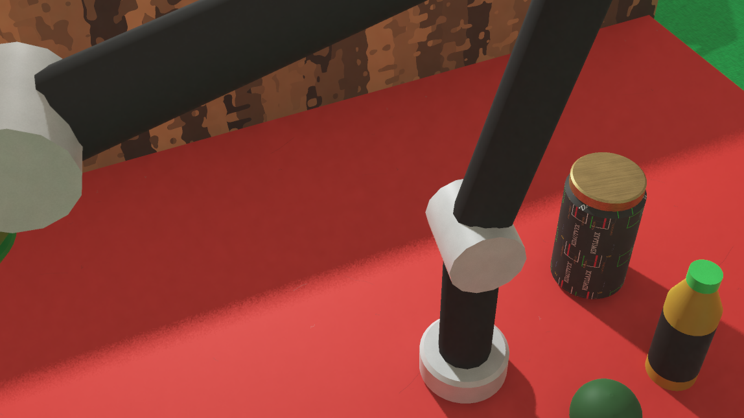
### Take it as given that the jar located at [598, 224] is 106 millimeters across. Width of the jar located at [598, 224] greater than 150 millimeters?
no

